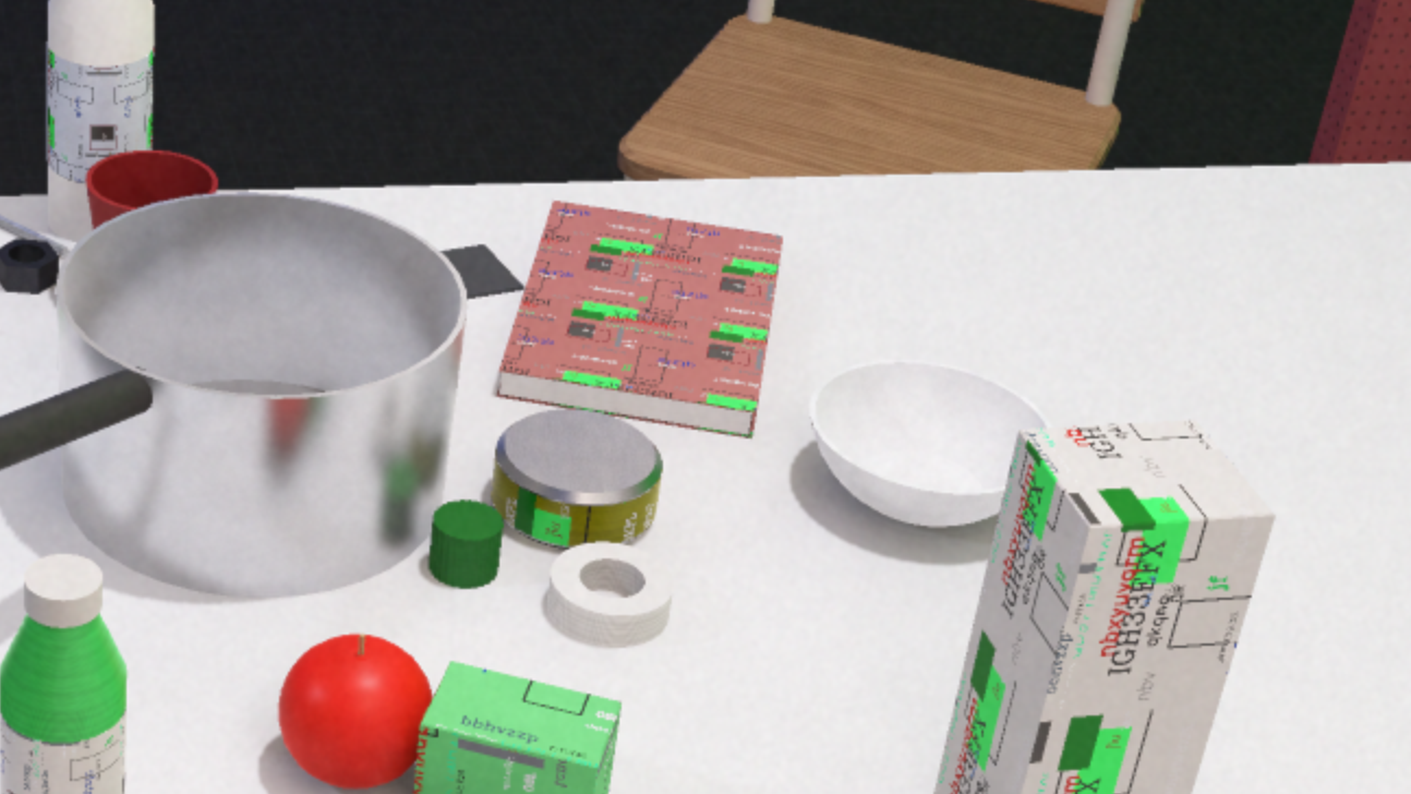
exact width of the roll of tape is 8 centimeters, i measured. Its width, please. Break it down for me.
Real span ≈ 8.0 cm (from the question)
So the width is 8.0 cm.
